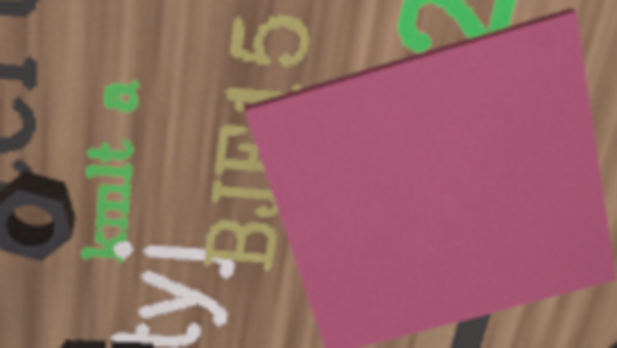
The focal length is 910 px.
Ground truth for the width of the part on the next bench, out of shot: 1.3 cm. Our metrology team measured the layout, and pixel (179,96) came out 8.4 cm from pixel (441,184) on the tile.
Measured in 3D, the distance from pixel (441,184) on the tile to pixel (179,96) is 8.4 cm.
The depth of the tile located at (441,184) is 28.4 cm.
